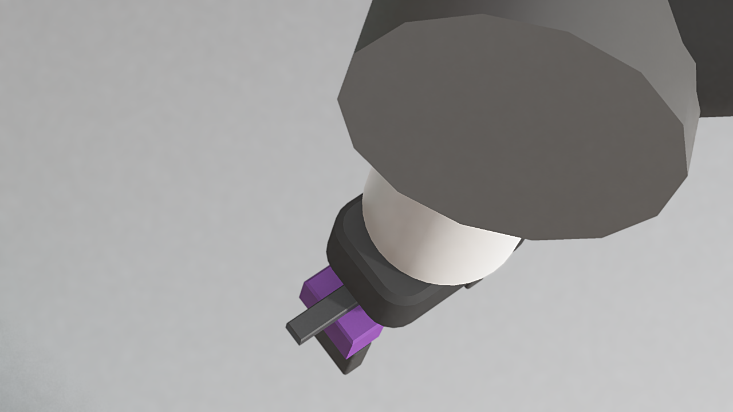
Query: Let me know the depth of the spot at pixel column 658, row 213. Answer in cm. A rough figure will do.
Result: 40 cm
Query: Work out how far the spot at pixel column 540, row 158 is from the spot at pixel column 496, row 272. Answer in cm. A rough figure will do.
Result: 157 cm
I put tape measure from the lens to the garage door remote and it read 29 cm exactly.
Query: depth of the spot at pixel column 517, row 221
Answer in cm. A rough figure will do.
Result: 42 cm
